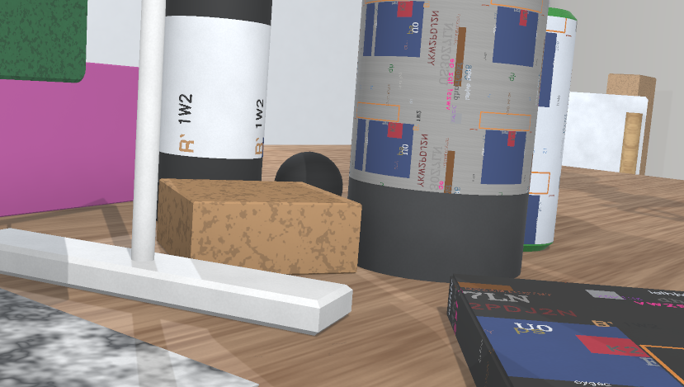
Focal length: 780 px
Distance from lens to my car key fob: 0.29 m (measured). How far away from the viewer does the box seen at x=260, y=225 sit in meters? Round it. 0.33
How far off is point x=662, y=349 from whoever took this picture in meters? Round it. 0.22
